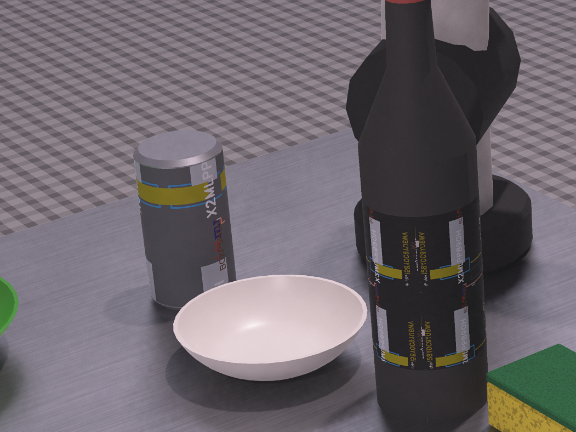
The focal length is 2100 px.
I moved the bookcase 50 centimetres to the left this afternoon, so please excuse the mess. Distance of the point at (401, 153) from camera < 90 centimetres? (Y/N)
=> N
